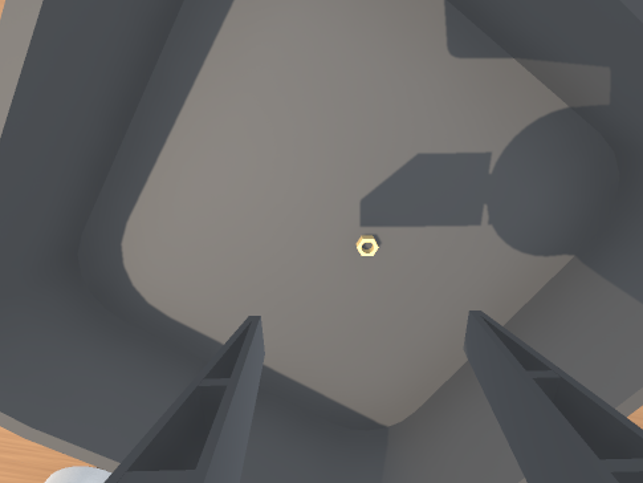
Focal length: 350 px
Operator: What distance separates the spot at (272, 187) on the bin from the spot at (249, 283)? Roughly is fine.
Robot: 6 cm
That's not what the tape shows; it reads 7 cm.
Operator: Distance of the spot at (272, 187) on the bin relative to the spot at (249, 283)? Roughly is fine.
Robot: 7 cm
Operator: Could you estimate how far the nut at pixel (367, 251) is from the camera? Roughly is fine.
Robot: 23 cm
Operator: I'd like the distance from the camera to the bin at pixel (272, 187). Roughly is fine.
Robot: 22 cm
